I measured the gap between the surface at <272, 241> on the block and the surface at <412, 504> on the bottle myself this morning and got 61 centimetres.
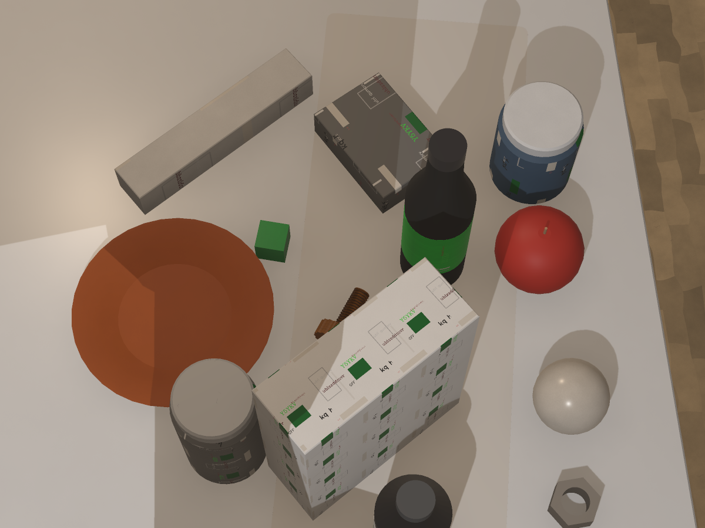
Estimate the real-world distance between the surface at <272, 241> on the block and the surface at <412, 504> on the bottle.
61 centimetres, going by the figure you gave.
